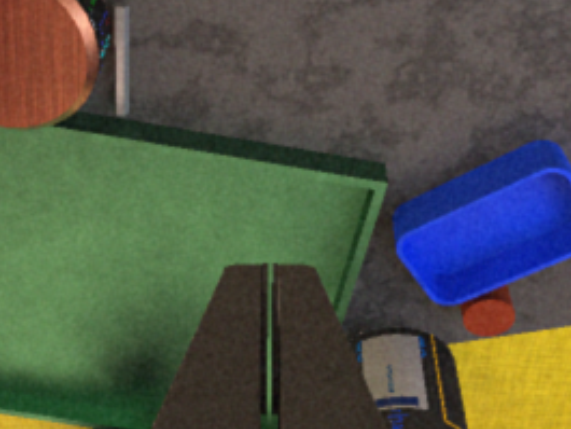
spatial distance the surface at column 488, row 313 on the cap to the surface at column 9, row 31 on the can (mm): 287
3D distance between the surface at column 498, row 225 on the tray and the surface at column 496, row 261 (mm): 21
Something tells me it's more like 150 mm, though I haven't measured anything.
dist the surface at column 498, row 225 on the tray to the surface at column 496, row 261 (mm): 21
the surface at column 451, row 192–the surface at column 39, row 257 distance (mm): 231
